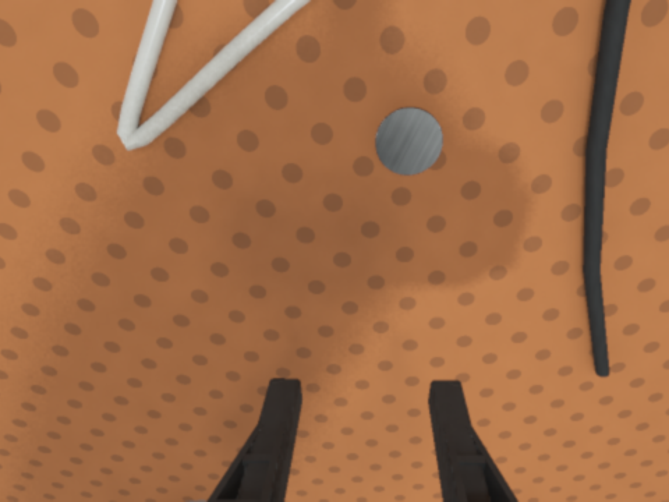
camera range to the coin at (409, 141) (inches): 5
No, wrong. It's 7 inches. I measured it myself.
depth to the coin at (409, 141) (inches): 7
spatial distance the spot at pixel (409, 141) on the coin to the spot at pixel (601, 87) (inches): 3
